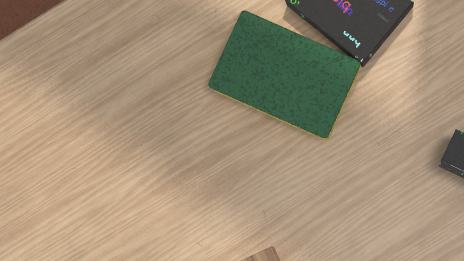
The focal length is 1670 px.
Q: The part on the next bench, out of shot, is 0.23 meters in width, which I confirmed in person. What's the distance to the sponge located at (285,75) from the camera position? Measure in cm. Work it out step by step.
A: Actual size ~ 7.1 cm
Edges: (267, 114), (302, 35)
Size in pixels = sqrt((302 - 267)**2 + (114 - 35)**2) = 86 px
Distance from the camera = focal length * actual size / size in pixels = 1670 * 7.1 / 86 = 137.9 cm
